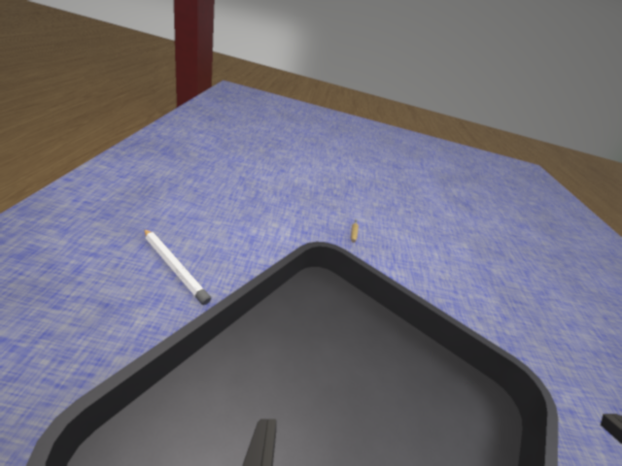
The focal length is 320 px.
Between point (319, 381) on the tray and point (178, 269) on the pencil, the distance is 13.7 centimetres.
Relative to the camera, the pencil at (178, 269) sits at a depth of 25.1 centimetres.
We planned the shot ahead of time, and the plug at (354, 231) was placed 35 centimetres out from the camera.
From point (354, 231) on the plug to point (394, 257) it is 5.1 centimetres.
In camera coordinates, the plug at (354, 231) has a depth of 35 centimetres.
